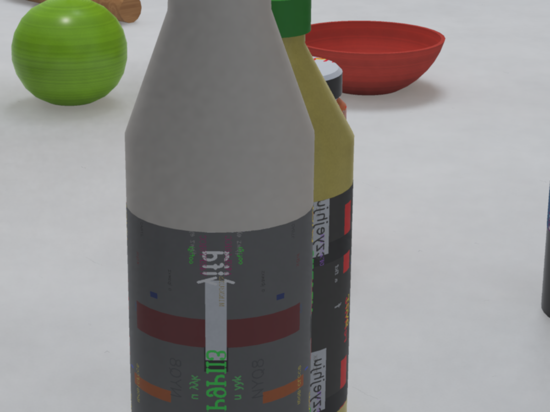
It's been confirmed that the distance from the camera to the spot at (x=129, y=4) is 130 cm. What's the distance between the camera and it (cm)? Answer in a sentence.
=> The distance from the camera to the spot at (x=129, y=4) is 130 cm.
